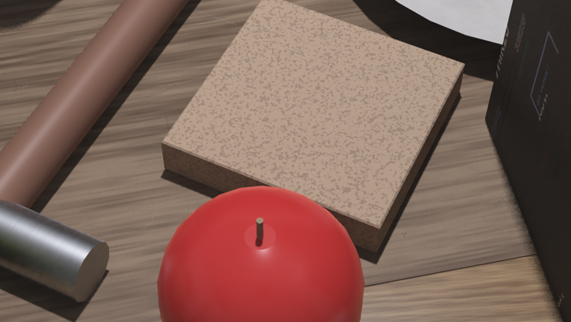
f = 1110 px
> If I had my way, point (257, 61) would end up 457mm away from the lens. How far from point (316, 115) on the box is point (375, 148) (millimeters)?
32mm
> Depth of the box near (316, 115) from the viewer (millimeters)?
502mm
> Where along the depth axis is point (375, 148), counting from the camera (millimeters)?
490mm
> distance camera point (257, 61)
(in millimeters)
521mm
